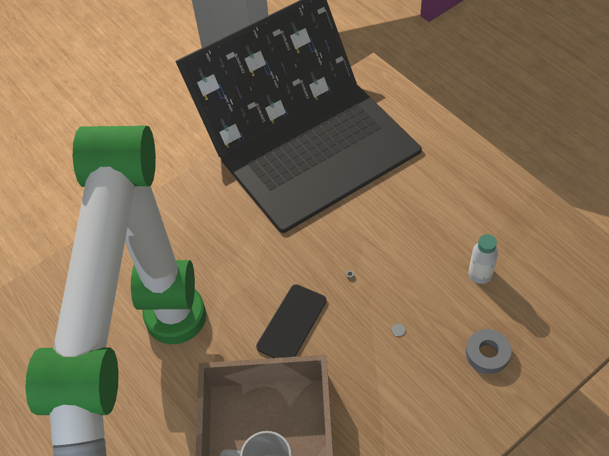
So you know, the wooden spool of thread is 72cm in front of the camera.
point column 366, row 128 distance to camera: 163cm
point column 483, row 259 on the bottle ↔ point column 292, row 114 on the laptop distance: 51cm
